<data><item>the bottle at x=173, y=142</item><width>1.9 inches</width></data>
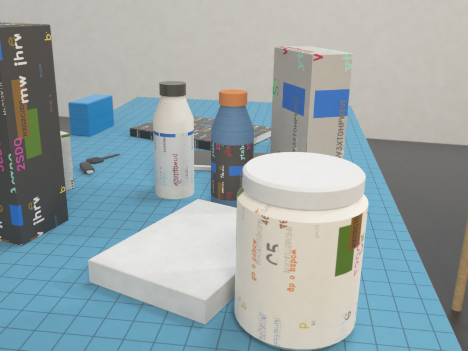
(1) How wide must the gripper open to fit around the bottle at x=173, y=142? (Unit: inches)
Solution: 1.9 inches
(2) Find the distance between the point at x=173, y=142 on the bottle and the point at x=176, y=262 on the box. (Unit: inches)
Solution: It comes to 8.3 inches.
